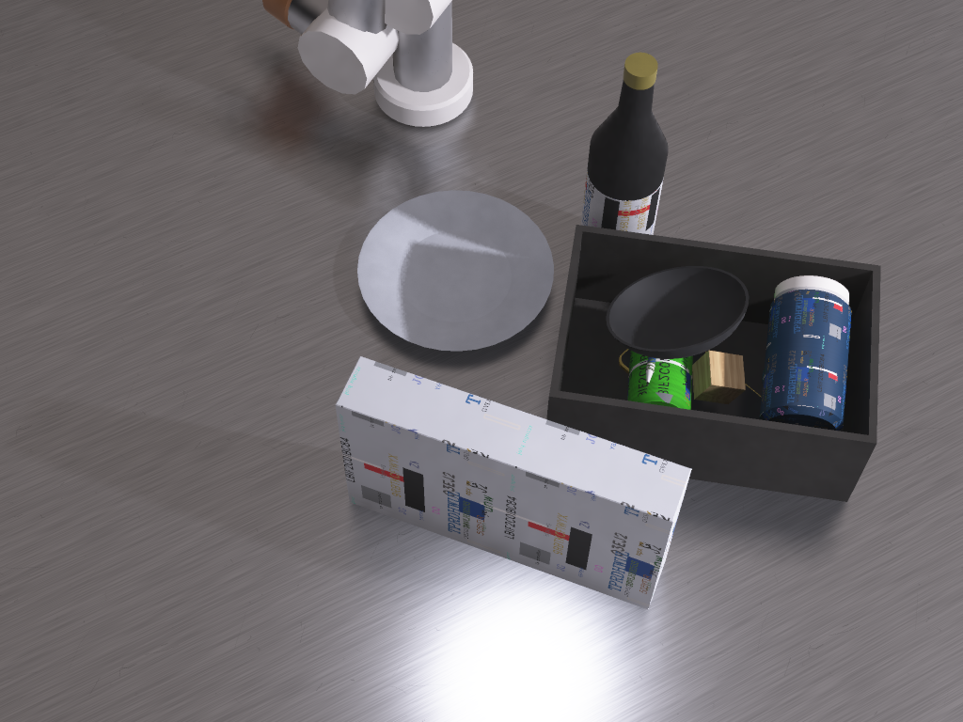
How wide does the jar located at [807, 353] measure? 0.07m
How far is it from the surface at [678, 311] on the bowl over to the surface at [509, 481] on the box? 0.29m
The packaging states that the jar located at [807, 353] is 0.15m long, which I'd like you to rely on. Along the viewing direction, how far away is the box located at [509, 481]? 1.29m
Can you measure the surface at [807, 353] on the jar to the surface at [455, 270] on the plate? 0.4m
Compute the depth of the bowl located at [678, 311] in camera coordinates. 1.47m
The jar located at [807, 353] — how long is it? 0.15m
